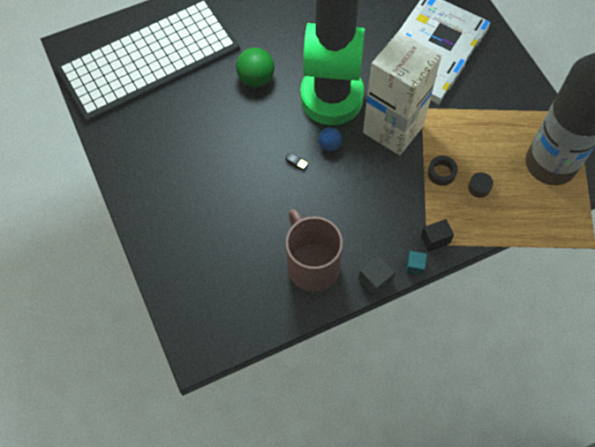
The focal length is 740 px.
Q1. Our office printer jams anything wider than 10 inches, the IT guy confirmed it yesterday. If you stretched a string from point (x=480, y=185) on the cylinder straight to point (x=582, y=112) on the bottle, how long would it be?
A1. 8.5 inches

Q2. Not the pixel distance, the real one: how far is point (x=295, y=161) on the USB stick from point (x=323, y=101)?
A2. 4.5 inches

